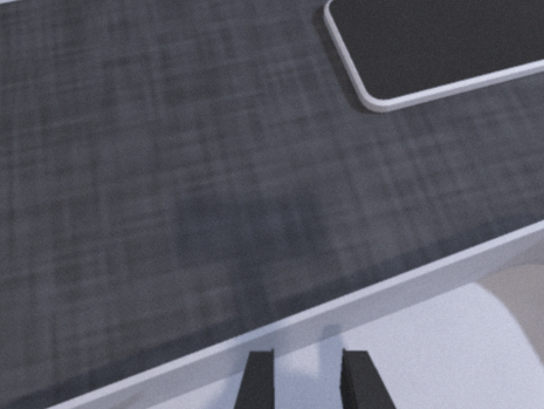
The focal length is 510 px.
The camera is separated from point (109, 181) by 24.4 cm.
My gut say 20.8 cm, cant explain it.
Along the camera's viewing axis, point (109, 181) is 24.4 cm out.
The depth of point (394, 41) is 26.7 cm.
